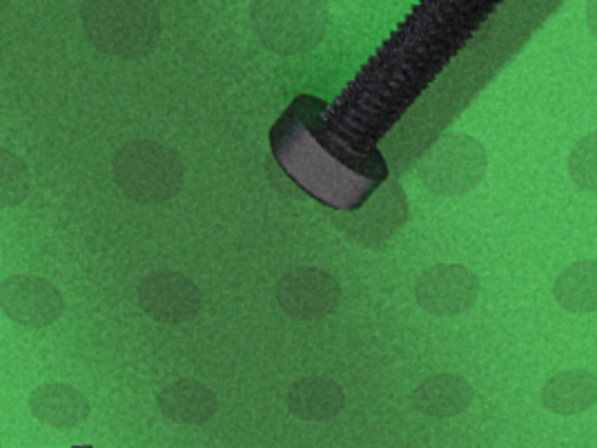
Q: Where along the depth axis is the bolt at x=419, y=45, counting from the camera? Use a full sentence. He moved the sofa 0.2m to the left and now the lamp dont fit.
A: Along the camera's viewing axis, the bolt at x=419, y=45 is 0.16m out.
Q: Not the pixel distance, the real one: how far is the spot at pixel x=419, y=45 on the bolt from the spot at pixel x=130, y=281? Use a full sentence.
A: The distance from the spot at pixel x=419, y=45 on the bolt to the spot at pixel x=130, y=281 is 0.09m.
